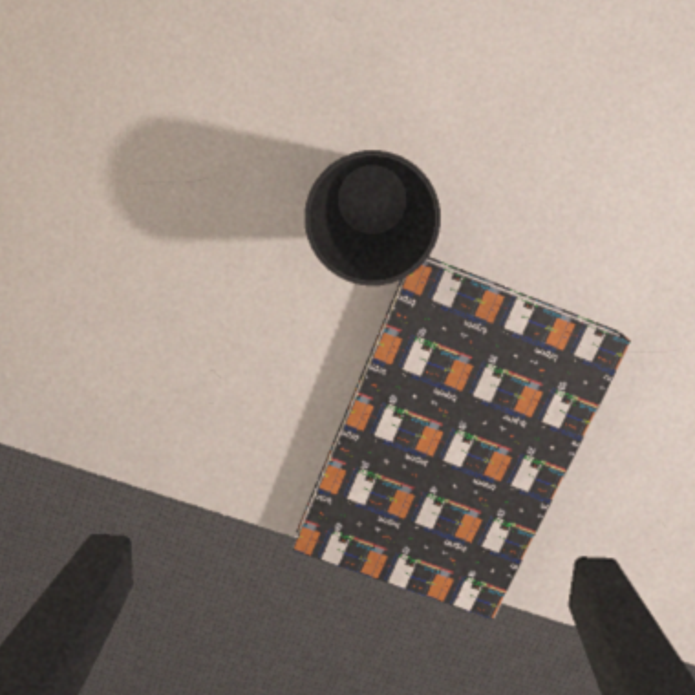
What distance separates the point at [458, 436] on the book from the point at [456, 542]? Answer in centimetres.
8.2 centimeters

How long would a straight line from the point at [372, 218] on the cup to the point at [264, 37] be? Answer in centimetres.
13.4 centimeters

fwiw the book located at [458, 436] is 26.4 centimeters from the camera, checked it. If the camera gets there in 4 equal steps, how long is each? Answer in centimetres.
6.6 centimeters

